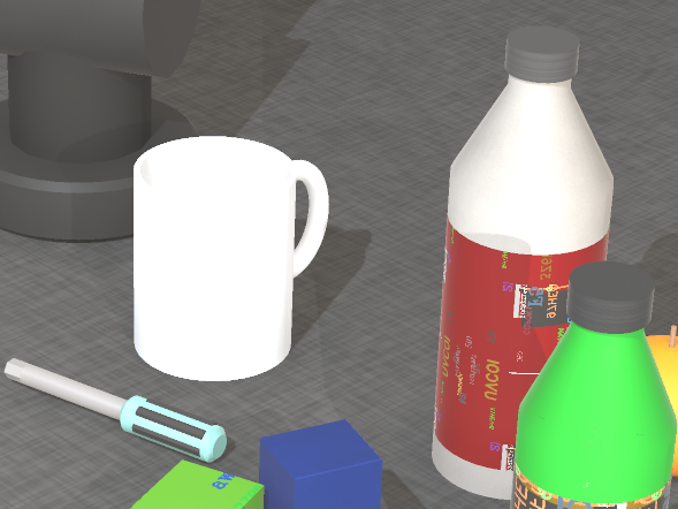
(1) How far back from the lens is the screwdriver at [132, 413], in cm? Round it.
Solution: roughly 108 cm
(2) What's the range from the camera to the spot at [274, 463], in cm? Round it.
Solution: roughly 98 cm
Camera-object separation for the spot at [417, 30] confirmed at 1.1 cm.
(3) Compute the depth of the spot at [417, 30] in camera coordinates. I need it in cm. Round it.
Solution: It looks closer to 154 cm, so I'd double-check that 1.1 cm.
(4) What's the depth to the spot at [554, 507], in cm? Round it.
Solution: roughly 86 cm
